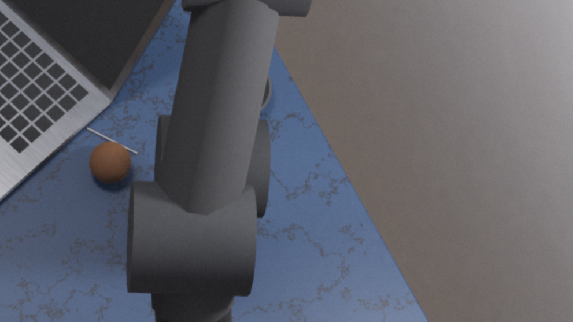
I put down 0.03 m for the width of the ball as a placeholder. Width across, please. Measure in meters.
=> 0.05 m
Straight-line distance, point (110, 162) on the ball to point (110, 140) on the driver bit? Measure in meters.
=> 0.06 m
